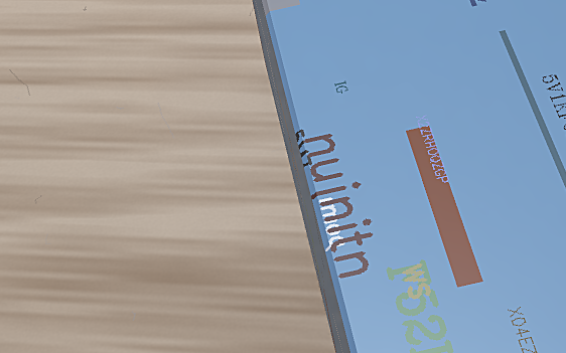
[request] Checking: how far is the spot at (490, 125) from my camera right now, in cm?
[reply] About 19 cm.
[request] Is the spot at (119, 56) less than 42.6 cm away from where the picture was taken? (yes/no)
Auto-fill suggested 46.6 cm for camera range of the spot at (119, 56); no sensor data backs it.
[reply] Yes.
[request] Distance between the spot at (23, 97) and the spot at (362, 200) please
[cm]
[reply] About 14.9 cm.
